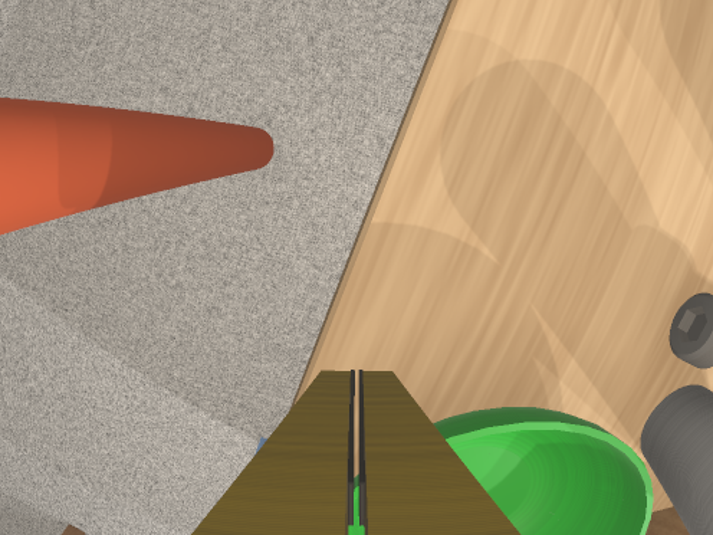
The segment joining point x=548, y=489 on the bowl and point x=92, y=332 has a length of 116.6 centimeters.
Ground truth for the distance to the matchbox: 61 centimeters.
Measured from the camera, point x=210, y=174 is 60.8 centimeters away.
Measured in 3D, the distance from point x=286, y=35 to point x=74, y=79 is 52.7 centimeters.
